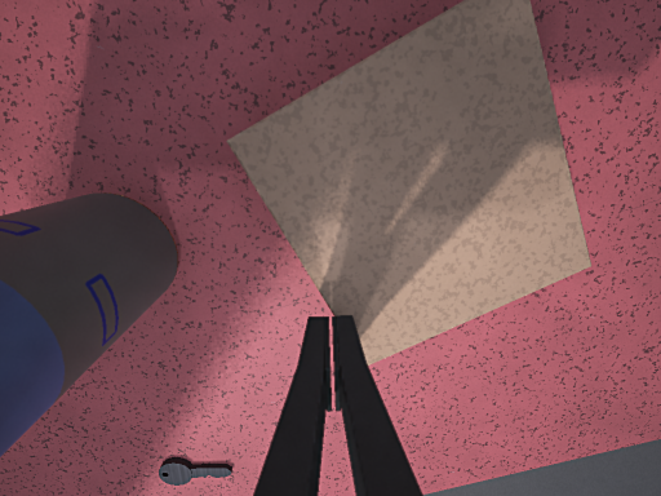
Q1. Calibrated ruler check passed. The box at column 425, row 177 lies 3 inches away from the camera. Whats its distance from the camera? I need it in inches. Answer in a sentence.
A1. The distance between the lens and the box at column 425, row 177 is 3 inches.

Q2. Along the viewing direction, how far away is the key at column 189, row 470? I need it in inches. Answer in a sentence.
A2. Relative to the camera, the key at column 189, row 470 sits at a depth of 5.5 inches.

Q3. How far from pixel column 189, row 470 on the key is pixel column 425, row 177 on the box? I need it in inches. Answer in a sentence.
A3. The vector from pixel column 425, row 177 on the box to pixel column 189, row 470 on the key has a length of 6.4 inches.

